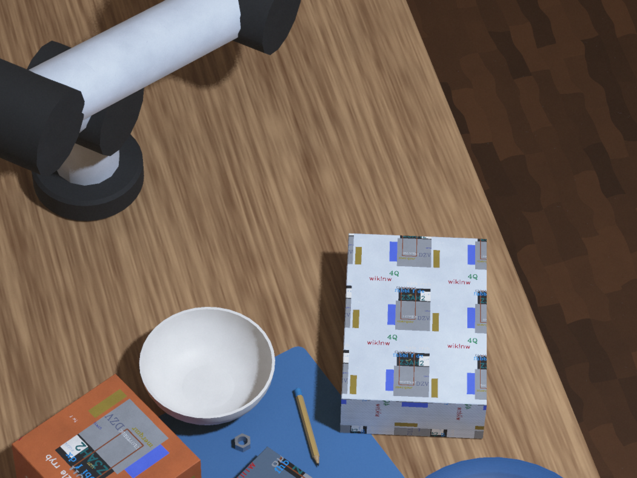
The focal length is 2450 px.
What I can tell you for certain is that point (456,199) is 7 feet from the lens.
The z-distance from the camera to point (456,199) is 7 feet.
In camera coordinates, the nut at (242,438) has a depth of 6 feet.
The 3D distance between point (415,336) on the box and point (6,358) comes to 1 foot.
